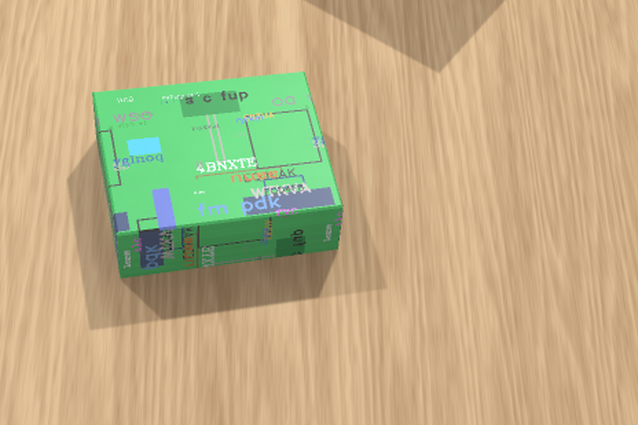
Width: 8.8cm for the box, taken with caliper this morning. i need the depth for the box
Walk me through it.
True size ≈ 8.8 cm, as given
Endpoints: (105, 185), (327, 155)
Apparent size = √((327 - 105)² + (185 - 155)²) = 224 px
Focal length ≈ 1420 px
Depth = focal length · true size / apparent size = 1420 · 8.8 / 224 = 55.8 cm
